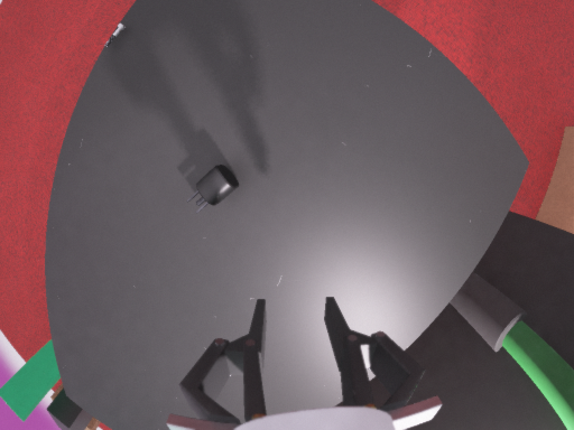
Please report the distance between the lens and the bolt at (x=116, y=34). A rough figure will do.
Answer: approximately 16 centimetres
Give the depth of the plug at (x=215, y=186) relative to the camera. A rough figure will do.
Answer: approximately 18 centimetres
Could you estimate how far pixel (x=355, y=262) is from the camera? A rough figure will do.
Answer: approximately 23 centimetres
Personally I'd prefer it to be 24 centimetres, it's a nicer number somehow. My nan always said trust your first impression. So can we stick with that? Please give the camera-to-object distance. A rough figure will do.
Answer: approximately 23 centimetres
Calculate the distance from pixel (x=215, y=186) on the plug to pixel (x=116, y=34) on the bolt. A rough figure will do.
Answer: approximately 24 centimetres
